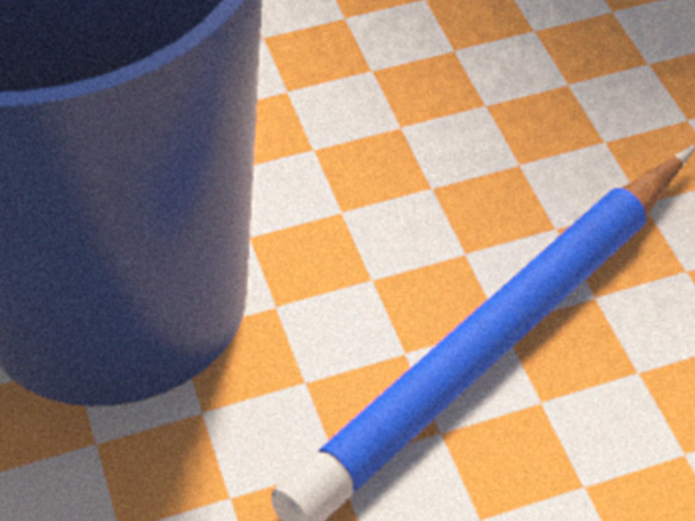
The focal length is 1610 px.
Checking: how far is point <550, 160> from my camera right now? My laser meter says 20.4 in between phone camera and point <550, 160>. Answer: 20.4 in
